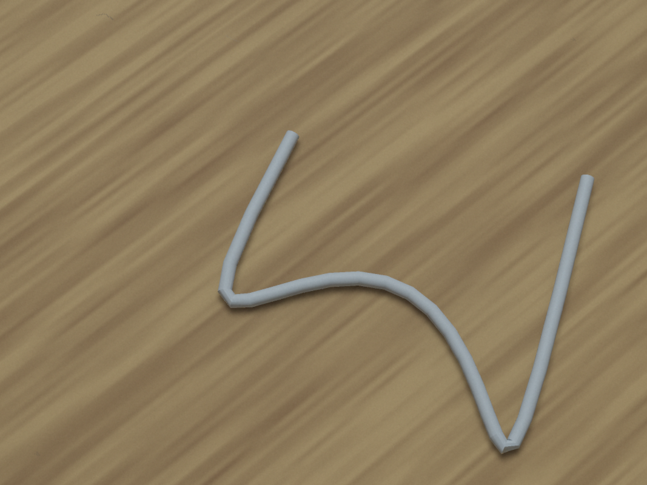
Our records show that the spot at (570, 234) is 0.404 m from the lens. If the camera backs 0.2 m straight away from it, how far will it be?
That comes to 0.604 m.
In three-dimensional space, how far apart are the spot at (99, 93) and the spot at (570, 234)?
The Euclidean distance from the spot at (99, 93) to the spot at (570, 234) measures 0.134 m.
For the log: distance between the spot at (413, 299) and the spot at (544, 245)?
The 3D distance between the spot at (413, 299) and the spot at (544, 245) comes to 0.039 m.
